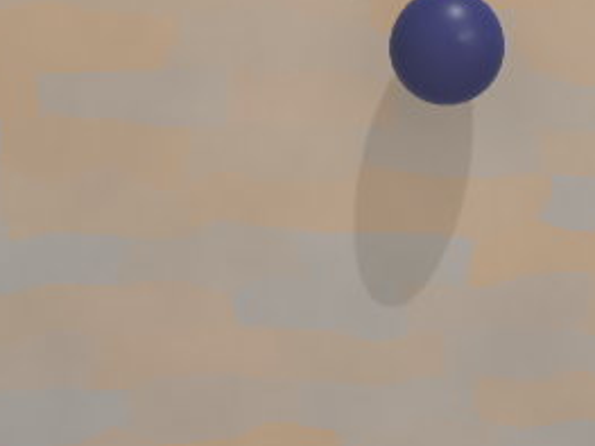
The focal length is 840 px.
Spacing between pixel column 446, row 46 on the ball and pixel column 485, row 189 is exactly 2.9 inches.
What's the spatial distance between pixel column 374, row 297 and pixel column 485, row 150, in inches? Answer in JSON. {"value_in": 3.1}
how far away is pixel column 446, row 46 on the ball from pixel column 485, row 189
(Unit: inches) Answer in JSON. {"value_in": 2.9}
